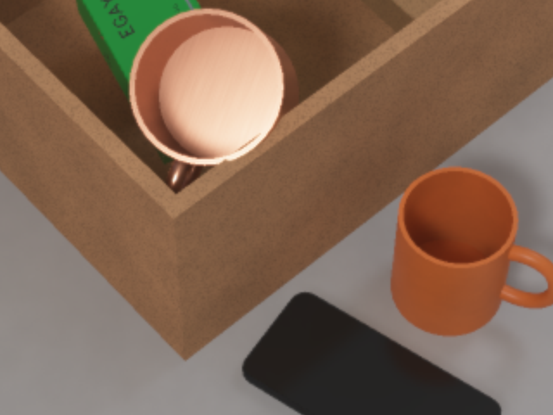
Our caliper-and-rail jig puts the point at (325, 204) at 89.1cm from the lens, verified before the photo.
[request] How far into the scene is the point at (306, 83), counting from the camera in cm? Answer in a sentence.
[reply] In camera coordinates, the point at (306, 83) has a depth of 98.4 cm.
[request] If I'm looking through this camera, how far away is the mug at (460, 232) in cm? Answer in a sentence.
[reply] The mug at (460, 232) has a depth from the camera of 92.4 cm.
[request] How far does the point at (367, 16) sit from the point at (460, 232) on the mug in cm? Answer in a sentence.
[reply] Measured in 3D, the distance from the point at (460, 232) on the mug to the point at (367, 16) is 14.9 cm.
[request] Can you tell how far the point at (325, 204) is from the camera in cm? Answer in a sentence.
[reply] In camera coordinates, the point at (325, 204) has a depth of 89.1 cm.
